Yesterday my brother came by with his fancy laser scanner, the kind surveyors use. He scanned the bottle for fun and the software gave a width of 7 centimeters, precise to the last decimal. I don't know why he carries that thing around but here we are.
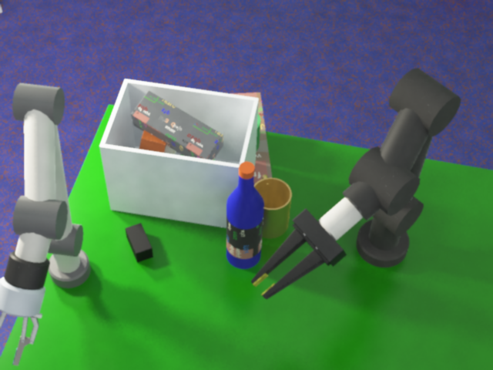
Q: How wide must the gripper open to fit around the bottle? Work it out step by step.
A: Actual size = 7.0 cm (from the question)
Answer: 7.0 cm
